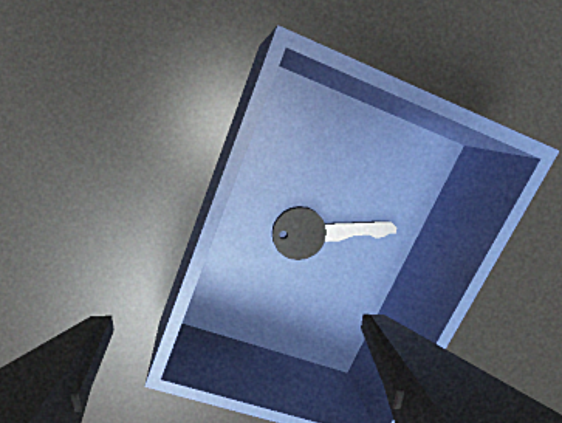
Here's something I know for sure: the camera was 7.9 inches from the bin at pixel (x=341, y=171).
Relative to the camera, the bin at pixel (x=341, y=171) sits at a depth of 7.9 inches.
